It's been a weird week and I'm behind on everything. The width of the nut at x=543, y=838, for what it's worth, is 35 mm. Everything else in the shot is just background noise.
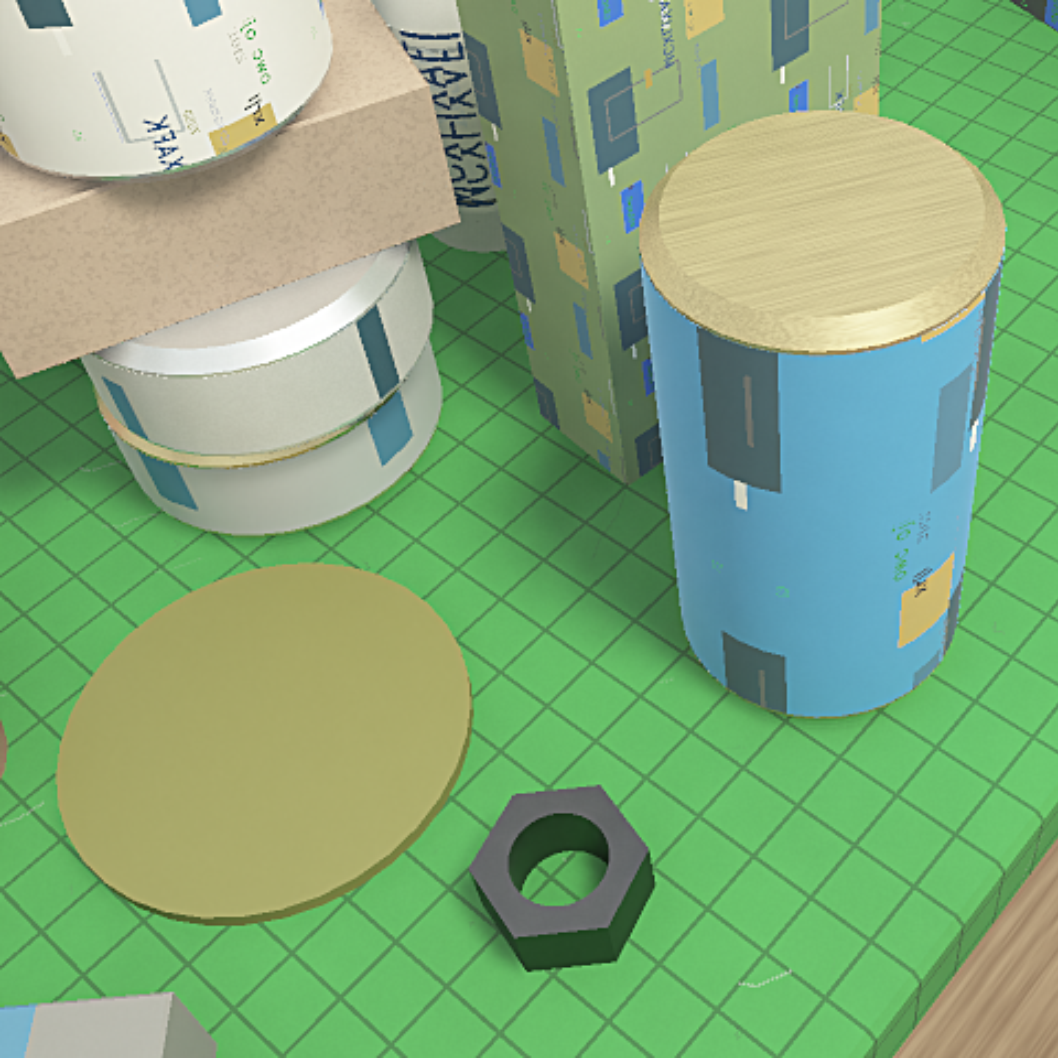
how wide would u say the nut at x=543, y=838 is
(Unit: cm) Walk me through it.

True size = 3.5 cm, as given
Answer: 3.5 cm
